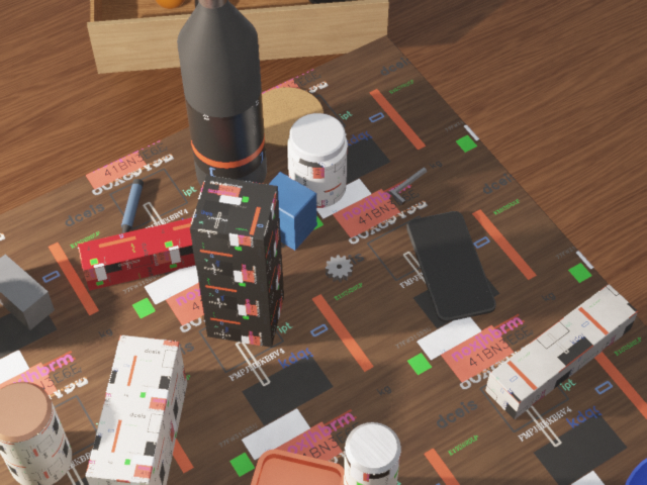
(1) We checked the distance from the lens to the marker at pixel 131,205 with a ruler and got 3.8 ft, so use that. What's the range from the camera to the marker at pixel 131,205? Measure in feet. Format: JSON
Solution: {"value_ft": 3.8}
